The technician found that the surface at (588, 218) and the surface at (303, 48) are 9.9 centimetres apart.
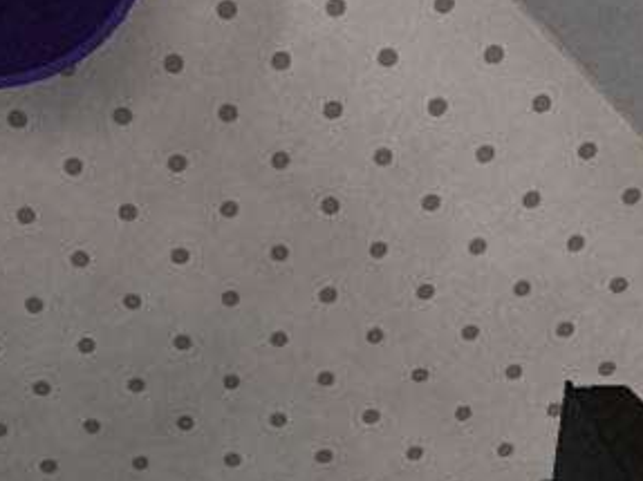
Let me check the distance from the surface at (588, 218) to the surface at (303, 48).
9.9 centimetres.
